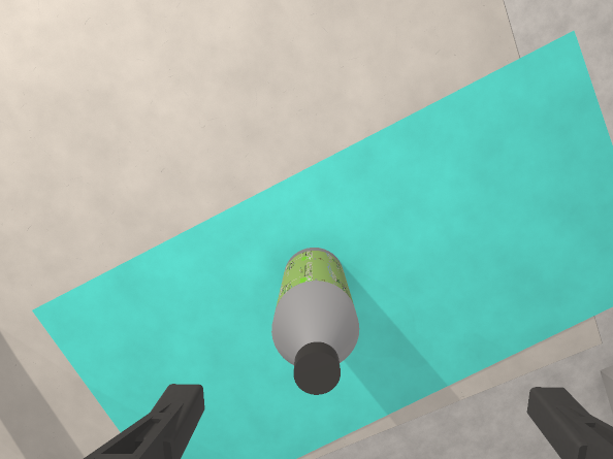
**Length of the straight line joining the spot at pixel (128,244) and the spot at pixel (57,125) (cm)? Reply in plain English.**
Close to 14.3 centimeters.

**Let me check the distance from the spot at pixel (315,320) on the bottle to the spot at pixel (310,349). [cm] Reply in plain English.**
Looks like 3 centimeters.

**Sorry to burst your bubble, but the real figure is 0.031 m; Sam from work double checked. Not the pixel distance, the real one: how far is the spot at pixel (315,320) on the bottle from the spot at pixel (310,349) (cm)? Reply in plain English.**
3.1 centimeters

